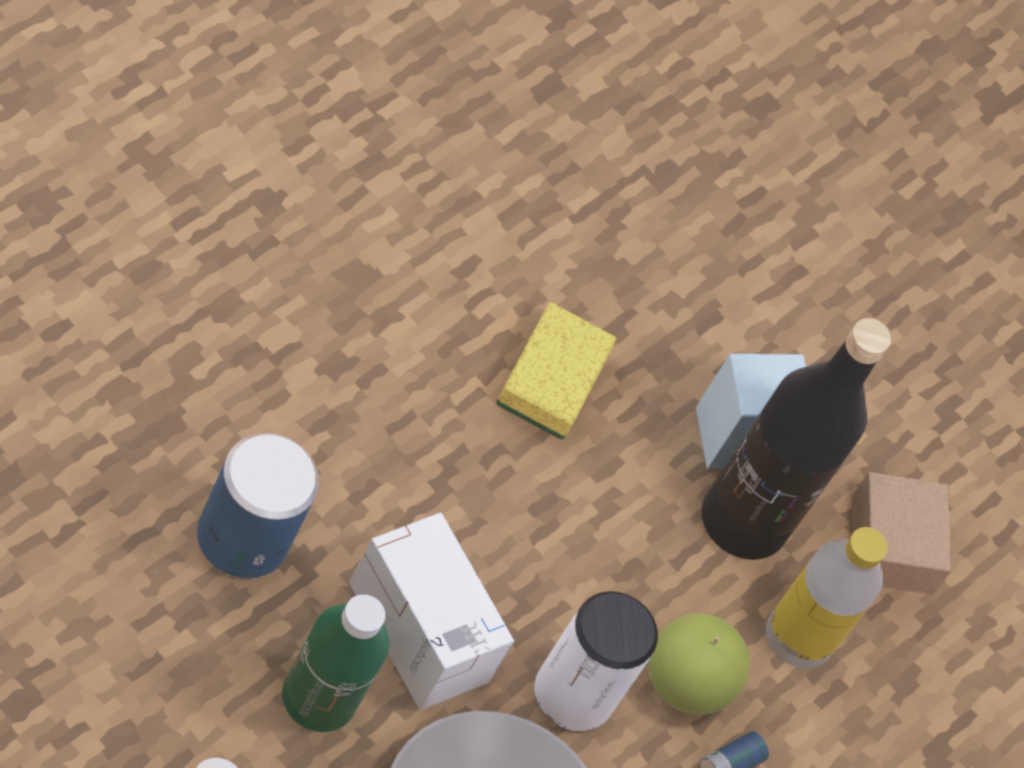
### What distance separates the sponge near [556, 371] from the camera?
3.32 meters

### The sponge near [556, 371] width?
0.06 meters

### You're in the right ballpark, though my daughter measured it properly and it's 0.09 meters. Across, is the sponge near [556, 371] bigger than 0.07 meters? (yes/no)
yes

